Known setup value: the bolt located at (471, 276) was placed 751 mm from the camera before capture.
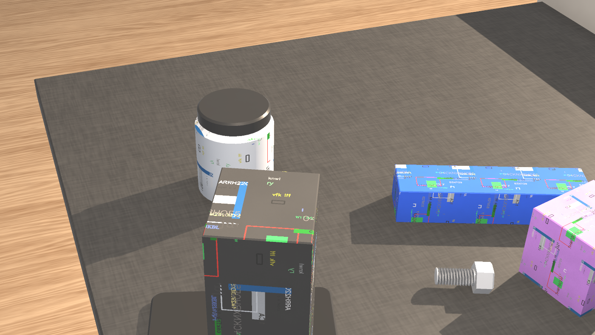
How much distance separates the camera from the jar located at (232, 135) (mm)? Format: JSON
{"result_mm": 806}
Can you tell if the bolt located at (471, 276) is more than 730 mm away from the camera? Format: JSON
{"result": true}
